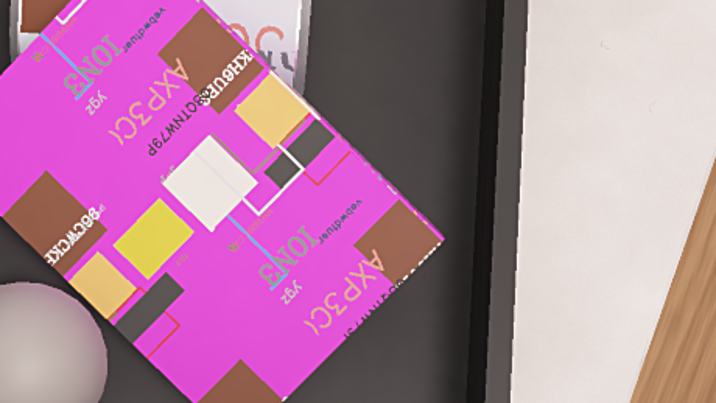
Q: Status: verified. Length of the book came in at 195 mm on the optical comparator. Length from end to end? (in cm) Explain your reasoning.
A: True span ≈ 19.5 cm, as given
Answer: 19.5 cm
